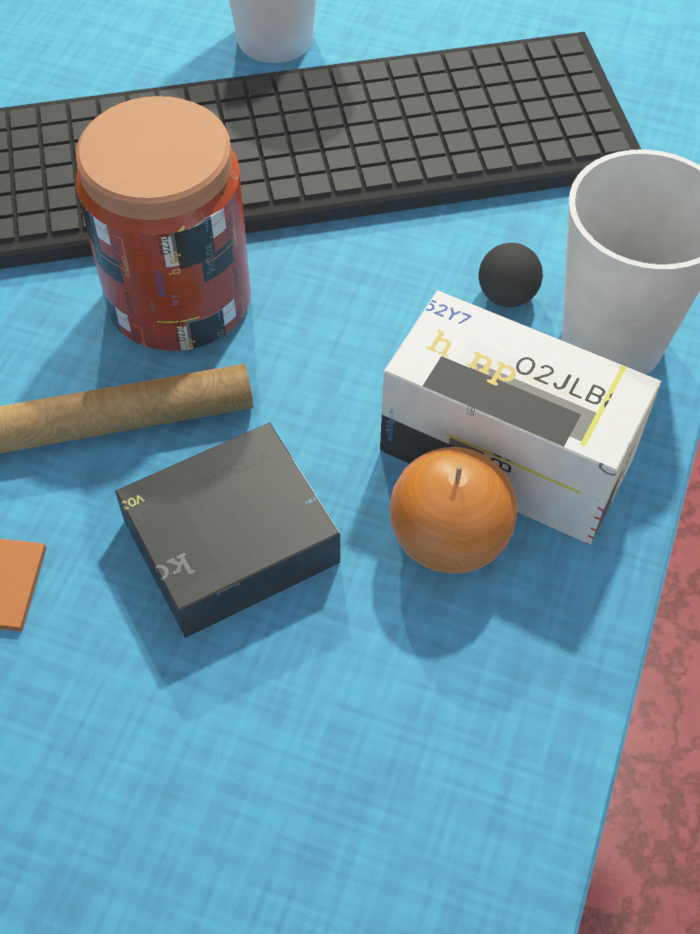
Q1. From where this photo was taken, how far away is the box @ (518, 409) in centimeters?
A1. 57.6

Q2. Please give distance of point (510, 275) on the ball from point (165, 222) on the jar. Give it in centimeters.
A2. 19.7

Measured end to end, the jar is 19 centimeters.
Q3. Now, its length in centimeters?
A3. 19

